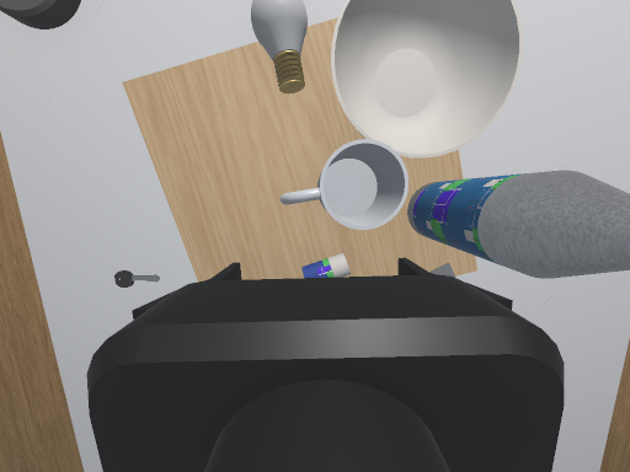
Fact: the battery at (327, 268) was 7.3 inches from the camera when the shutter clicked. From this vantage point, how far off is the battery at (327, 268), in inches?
7.3 inches
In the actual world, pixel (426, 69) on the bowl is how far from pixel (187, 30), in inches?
6.9 inches
